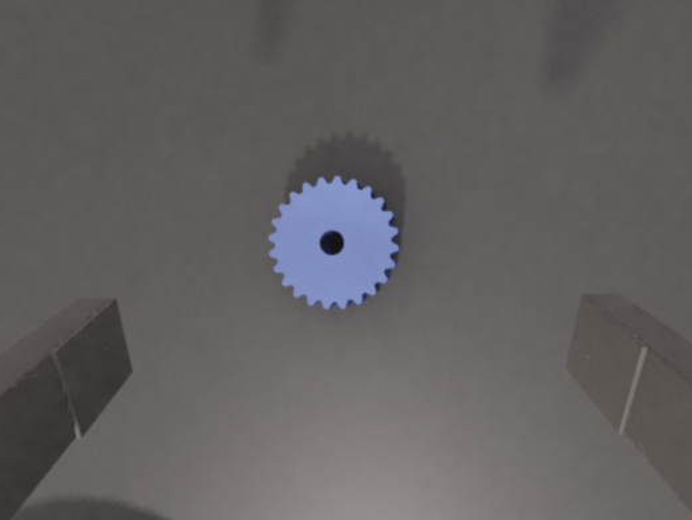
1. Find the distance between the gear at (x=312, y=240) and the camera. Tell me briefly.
It's about 15.7 centimetres away.
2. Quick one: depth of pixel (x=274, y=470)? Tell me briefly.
I'd estimate 17.9 centimetres.
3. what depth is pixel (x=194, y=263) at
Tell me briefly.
It's about 18.4 centimetres away.
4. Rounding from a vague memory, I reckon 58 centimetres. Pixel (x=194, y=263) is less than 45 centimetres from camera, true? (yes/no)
Yes.
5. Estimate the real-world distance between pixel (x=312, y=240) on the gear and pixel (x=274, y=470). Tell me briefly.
That's roughly 10.1 centimetres.
